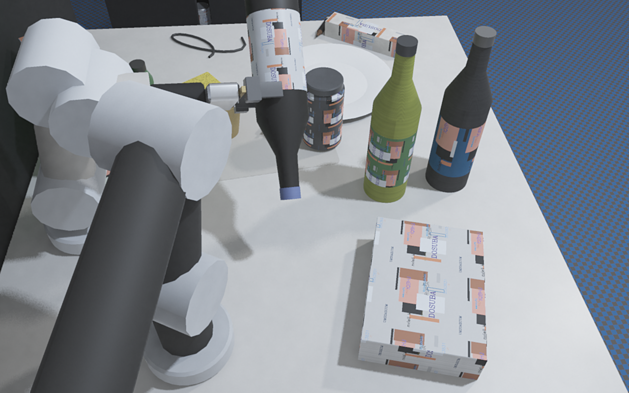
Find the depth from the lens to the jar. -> About 98.5 centimeters
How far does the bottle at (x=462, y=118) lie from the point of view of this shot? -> About 87.6 centimeters
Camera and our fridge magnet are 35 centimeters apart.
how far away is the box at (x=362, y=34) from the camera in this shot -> About 127.8 centimeters
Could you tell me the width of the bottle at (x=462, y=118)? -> About 7.4 centimeters
